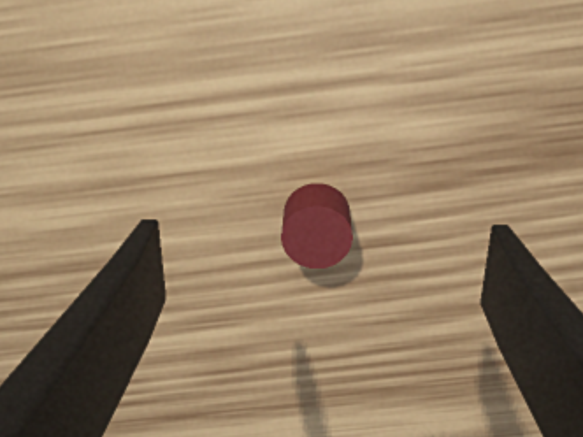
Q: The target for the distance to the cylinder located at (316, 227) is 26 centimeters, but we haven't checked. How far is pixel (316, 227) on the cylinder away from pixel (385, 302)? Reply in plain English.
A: About 6.3 centimeters apart.
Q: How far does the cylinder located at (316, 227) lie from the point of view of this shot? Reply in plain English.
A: The depth is 25 centimeters.
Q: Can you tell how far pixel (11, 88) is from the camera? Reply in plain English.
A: Approximately 25.2 centimeters.
